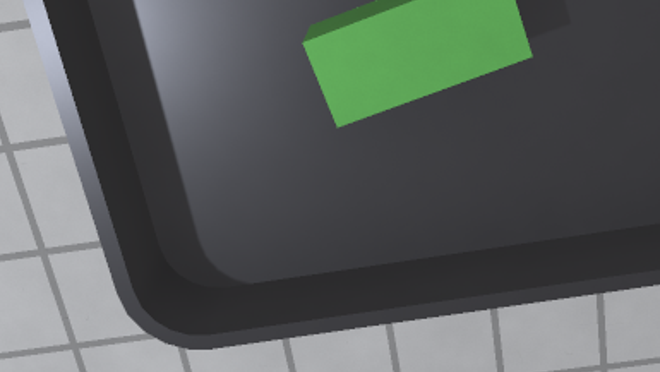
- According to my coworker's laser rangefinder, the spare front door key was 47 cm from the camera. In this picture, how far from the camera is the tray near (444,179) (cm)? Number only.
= 38.8
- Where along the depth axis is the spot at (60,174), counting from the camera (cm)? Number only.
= 40.1
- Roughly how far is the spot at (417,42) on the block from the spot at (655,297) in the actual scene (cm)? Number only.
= 18.7
